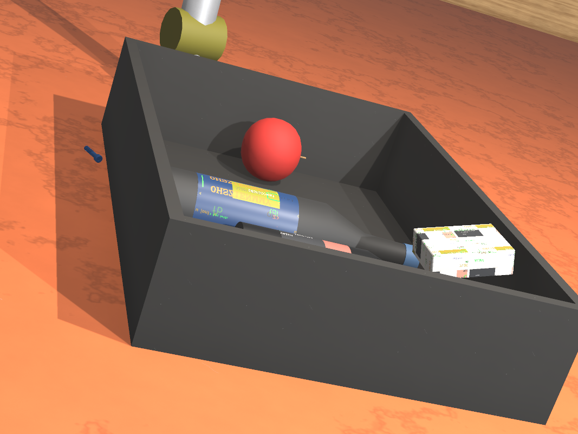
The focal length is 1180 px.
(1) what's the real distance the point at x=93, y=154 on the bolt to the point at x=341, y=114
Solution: 358 mm.
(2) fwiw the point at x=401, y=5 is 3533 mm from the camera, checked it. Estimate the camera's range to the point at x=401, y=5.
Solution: 3533 mm.
